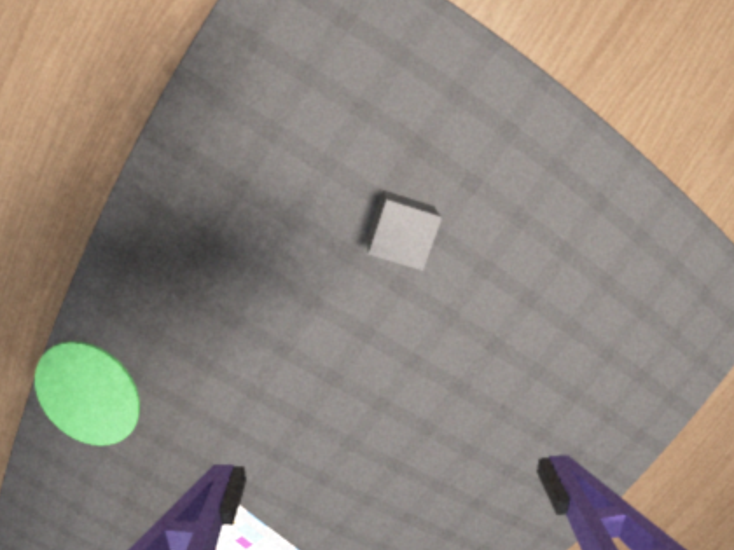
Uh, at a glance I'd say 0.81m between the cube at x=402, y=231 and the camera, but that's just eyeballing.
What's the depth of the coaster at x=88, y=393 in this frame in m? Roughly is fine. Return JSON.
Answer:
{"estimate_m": 0.4}
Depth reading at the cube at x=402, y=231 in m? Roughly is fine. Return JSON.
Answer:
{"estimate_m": 0.34}
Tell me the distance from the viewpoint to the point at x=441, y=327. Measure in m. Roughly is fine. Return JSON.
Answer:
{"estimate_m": 0.4}
